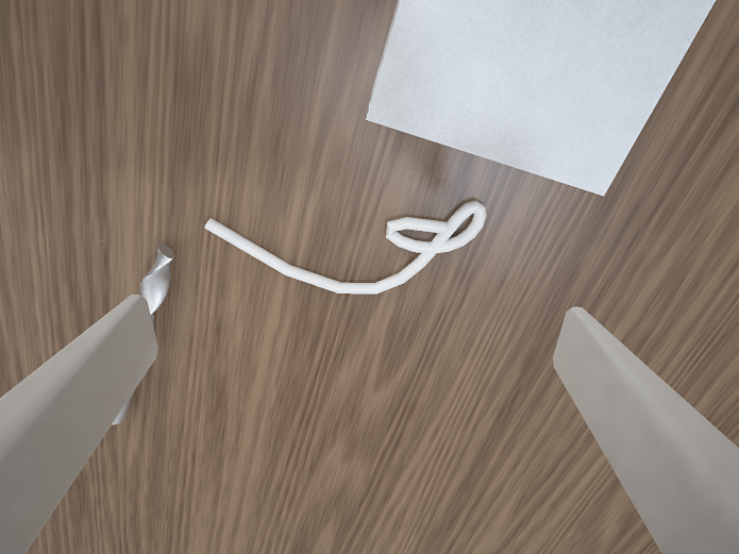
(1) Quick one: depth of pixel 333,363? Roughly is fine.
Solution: 21 centimeters
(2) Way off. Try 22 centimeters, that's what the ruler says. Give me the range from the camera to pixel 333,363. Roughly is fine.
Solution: 22 centimeters
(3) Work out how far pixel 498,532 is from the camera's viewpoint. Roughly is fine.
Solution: 28 centimeters
